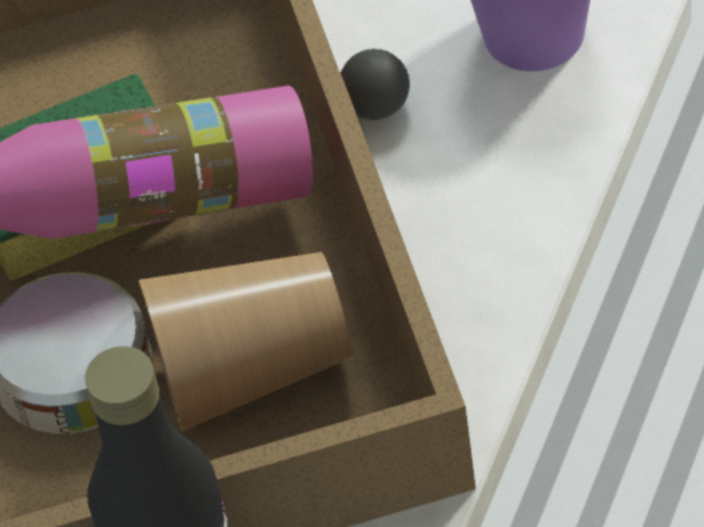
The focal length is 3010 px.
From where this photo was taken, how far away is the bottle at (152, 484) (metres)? 1.3 meters.
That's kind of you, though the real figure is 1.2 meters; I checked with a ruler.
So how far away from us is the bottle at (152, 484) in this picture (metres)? 1.2 meters.
